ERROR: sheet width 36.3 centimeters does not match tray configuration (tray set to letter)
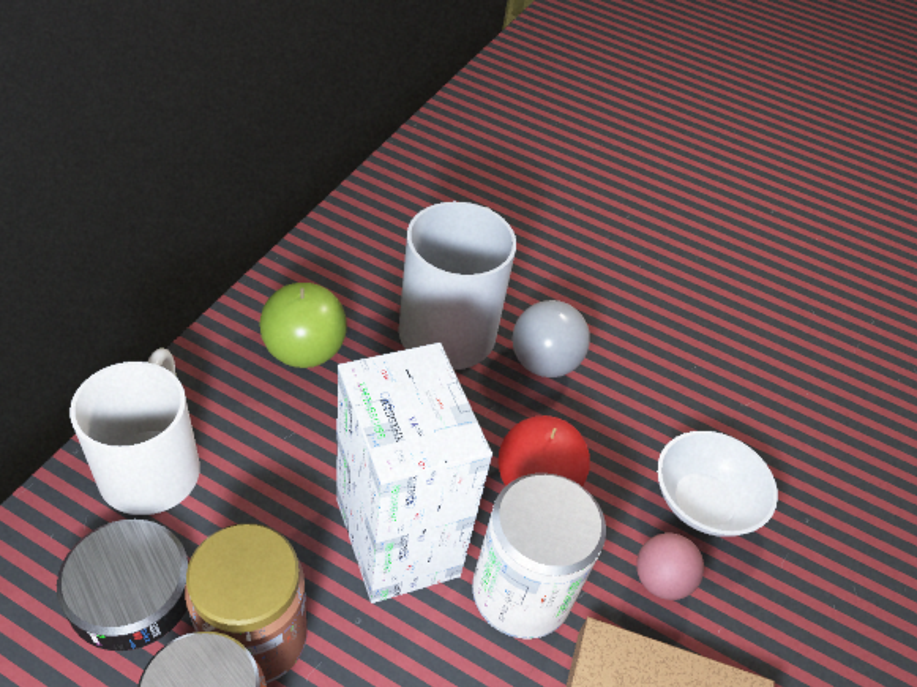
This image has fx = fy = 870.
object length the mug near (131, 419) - 11.3 centimeters
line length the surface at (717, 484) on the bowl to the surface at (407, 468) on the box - 32.6 centimeters
